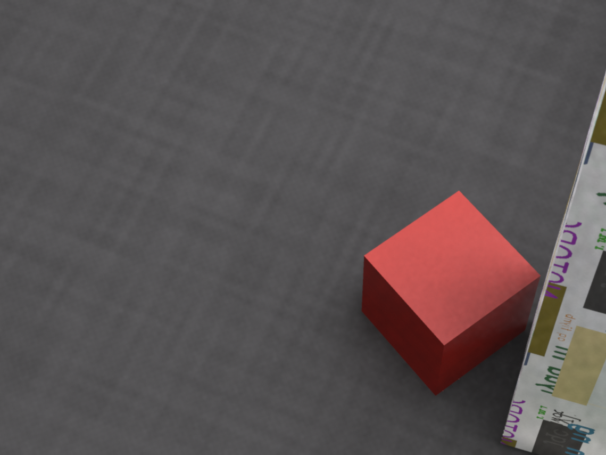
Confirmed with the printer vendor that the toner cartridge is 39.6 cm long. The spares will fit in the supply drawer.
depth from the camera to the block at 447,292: 42.5 cm
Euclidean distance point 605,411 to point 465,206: 8.2 cm
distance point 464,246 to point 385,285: 2.8 cm
